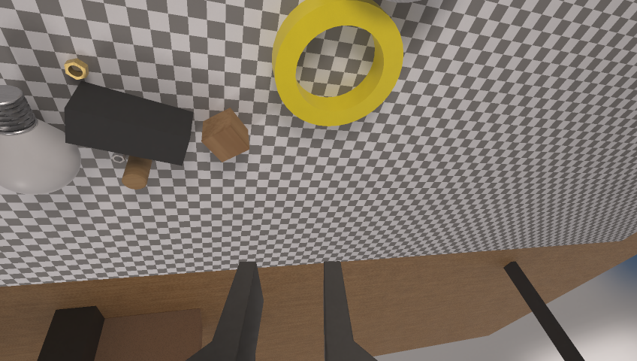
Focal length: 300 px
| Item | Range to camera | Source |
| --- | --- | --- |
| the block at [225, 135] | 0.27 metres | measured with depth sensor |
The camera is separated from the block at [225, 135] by 0.27 metres.
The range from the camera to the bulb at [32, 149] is 0.226 metres.
